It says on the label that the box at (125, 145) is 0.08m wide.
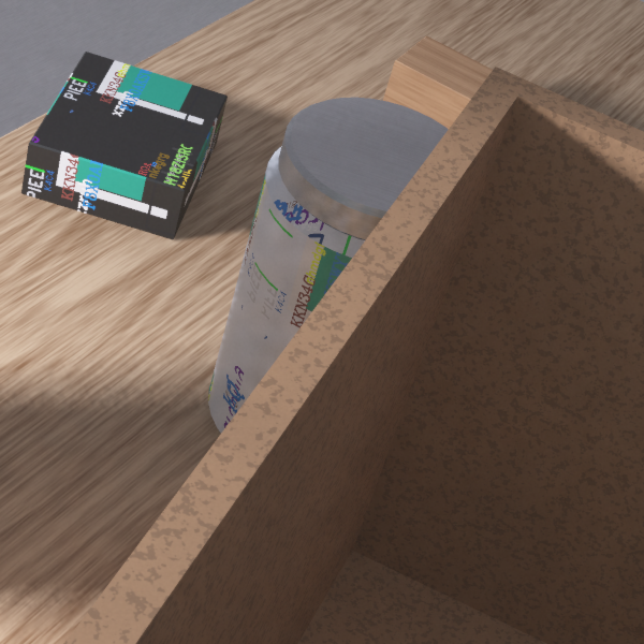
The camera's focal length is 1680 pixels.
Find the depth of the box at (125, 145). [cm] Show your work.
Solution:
True span: about 8.0 cm, as given
Opposite edges: (43, 119), (204, 169)
Span in the image = sqrt((204 - 43)^2 + (169 - 119)^2) = 169 px
Distance from the camera = focal length * true span / span in the image = 1680 * 8.0 / 169 = 79.5 cm
